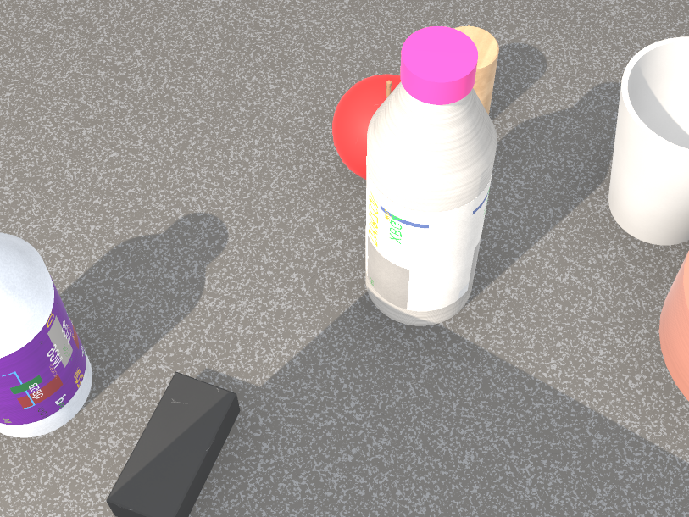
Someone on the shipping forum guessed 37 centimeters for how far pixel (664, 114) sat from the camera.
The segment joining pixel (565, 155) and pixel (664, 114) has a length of 6.2 centimeters.
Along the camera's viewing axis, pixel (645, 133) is 48.4 centimeters out.
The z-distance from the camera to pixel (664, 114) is 55.1 centimeters.
